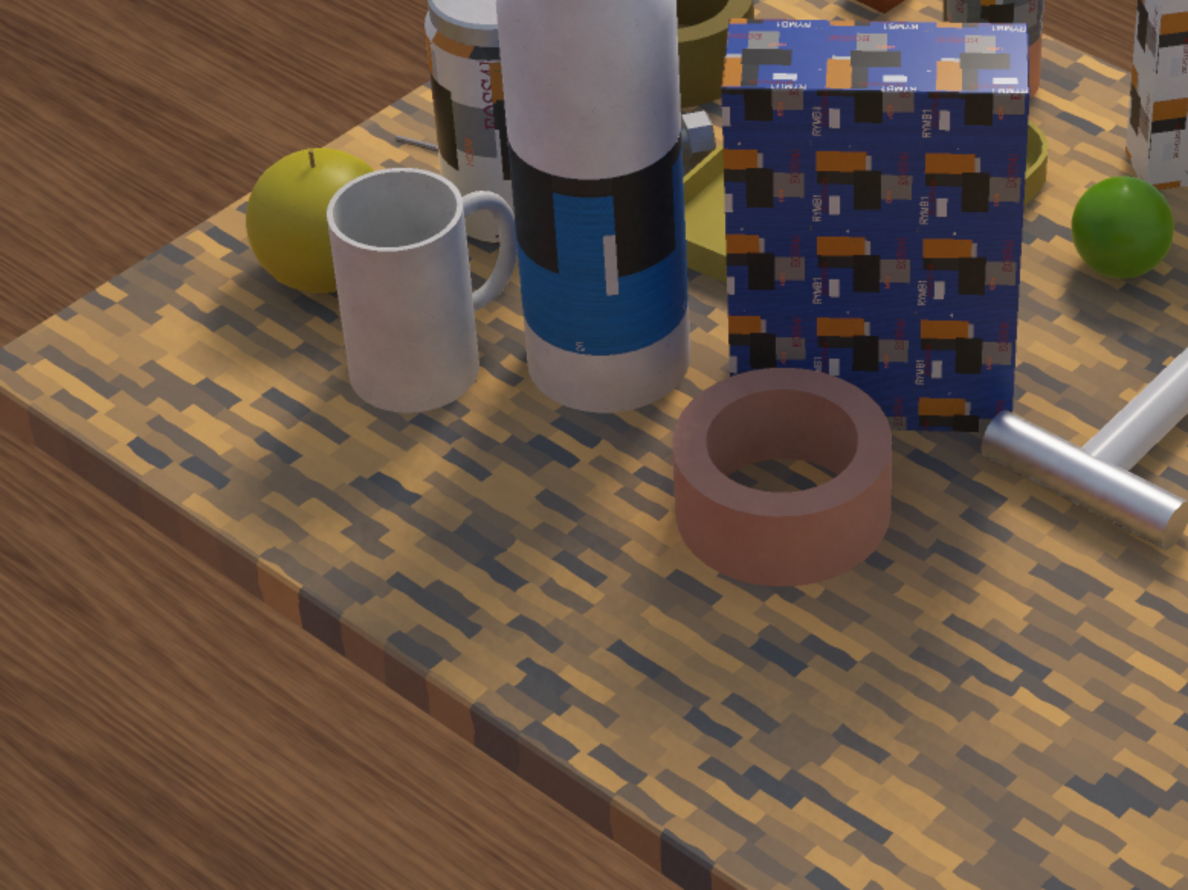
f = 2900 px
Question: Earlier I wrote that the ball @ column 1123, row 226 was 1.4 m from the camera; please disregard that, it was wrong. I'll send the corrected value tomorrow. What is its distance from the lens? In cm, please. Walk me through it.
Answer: Real span ≈ 5.6 cm
Edge pixels: (1086, 263), (1158, 191)
Span in the image = √((1158 − 1086)² + (263 − 191)²) = 102 px
Distance = focal length × real span / span in the image = 2900 × 5.6 / 102 = 159.2 cm
